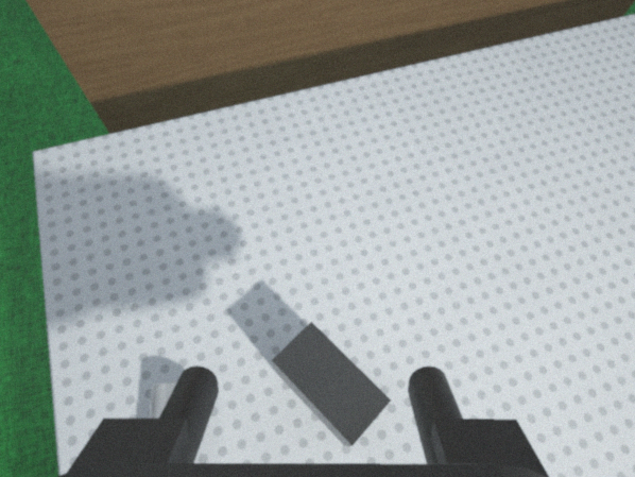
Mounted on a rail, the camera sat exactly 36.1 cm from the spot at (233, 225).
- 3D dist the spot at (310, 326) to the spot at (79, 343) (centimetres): 17.8
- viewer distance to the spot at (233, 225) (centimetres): 36.1
